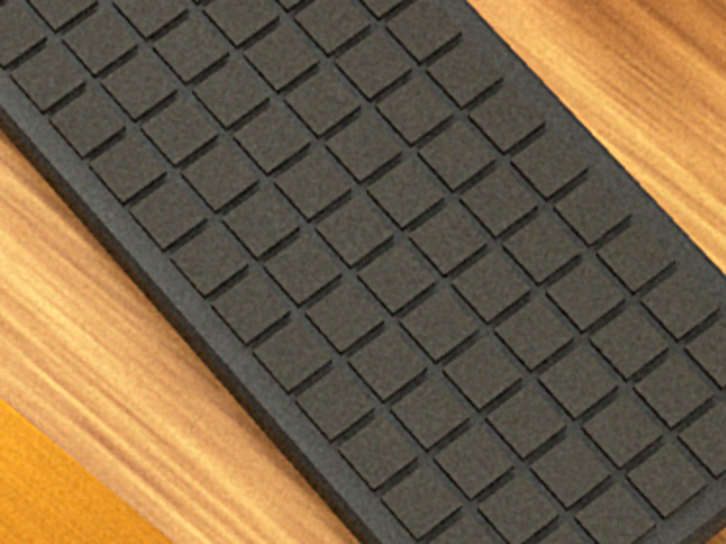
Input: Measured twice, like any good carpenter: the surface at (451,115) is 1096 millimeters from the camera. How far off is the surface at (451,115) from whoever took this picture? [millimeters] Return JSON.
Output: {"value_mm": 1096}
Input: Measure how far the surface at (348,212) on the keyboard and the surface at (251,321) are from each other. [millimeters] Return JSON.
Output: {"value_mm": 44}
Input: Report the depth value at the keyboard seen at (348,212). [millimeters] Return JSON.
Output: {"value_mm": 1082}
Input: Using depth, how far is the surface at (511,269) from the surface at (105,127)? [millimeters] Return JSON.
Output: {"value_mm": 125}
